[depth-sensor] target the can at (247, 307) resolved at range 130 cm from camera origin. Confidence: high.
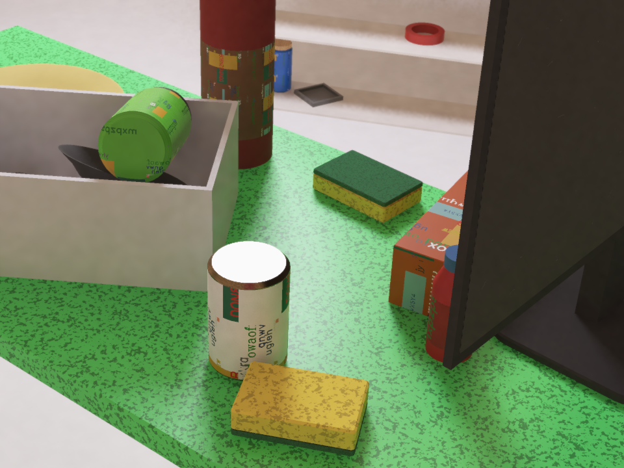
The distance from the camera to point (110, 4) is 516.3 cm.
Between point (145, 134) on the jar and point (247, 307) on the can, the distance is 30.8 cm.
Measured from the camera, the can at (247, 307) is 130 cm away.
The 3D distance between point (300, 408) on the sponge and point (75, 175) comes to 66.5 cm.
